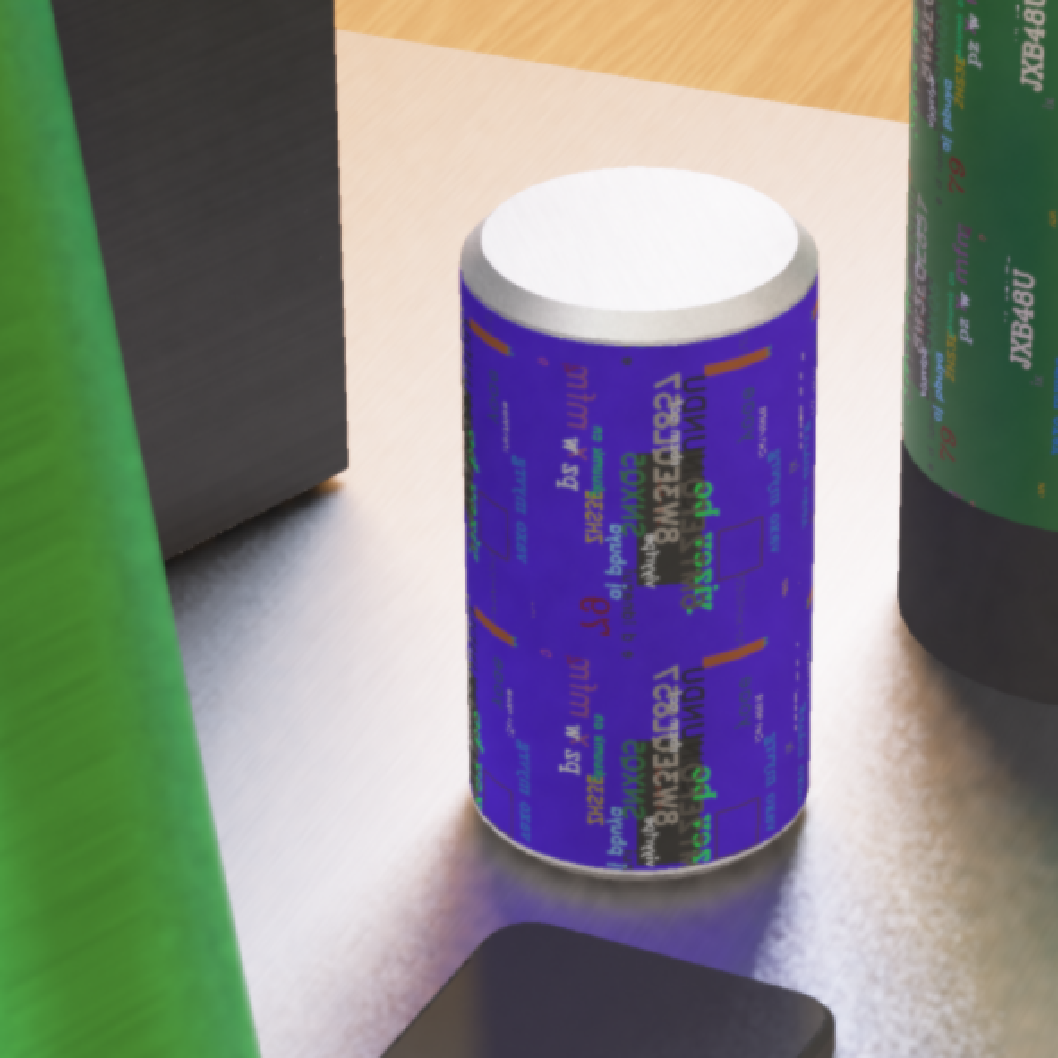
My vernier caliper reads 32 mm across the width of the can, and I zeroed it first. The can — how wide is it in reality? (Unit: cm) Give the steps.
Real size = 3.2 cm (from the question)
No estimate is needed, so the answer is 3.2 cm.
